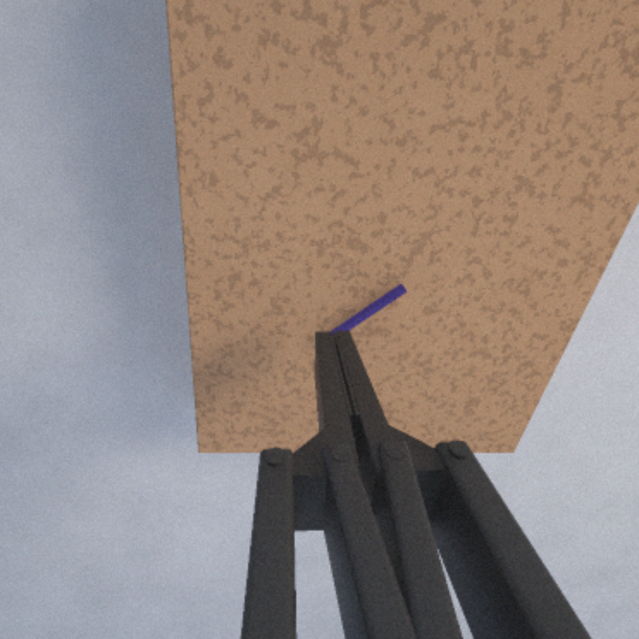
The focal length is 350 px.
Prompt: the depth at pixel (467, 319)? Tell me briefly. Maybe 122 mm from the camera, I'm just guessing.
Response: Close to 170 mm.

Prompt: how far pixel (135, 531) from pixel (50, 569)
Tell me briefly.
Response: My estimate is 92 mm.

